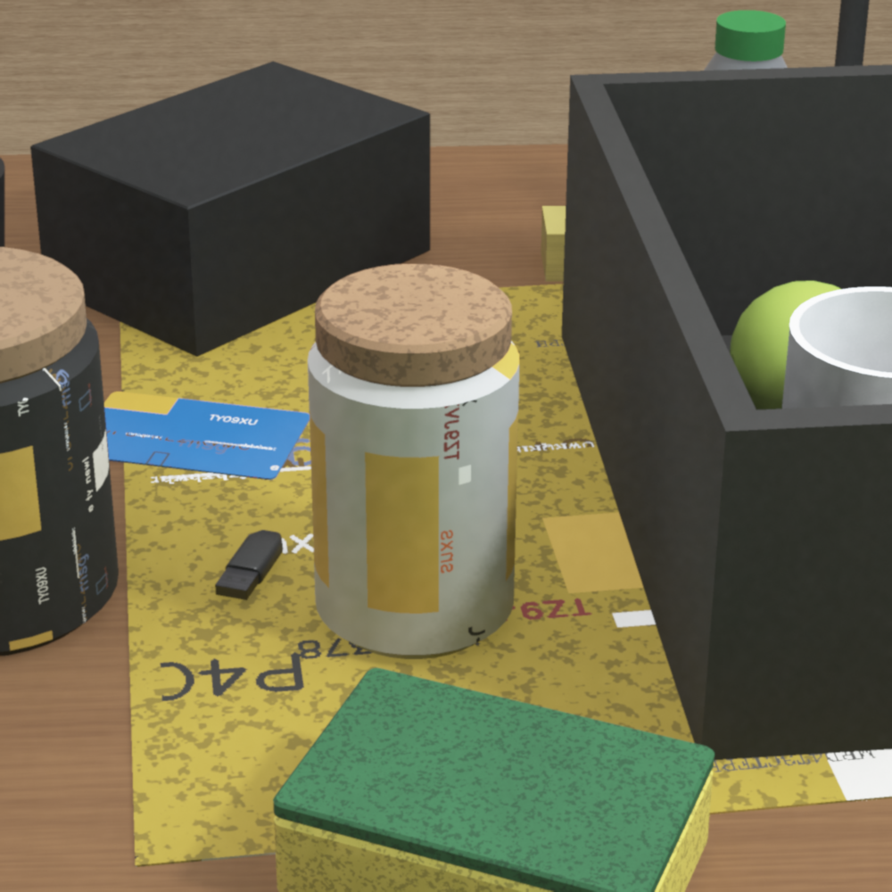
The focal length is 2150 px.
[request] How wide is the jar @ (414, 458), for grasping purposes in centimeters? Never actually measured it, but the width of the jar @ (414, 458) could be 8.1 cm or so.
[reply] 6.8
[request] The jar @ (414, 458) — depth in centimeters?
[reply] 68.5
